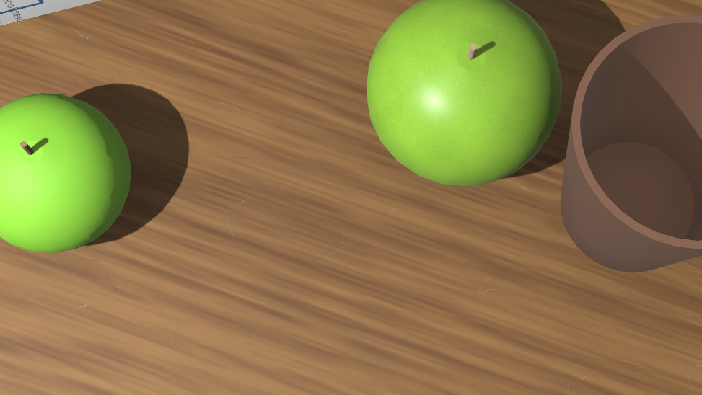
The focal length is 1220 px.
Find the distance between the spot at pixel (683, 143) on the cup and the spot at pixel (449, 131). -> About 11.4 cm
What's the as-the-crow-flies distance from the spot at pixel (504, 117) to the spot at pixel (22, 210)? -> About 19.3 cm
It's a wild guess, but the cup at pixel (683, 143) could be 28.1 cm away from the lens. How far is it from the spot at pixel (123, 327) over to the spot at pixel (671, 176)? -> About 24.8 cm
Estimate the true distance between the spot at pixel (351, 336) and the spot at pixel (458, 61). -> About 13 cm
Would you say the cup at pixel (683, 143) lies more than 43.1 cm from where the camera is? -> Yes
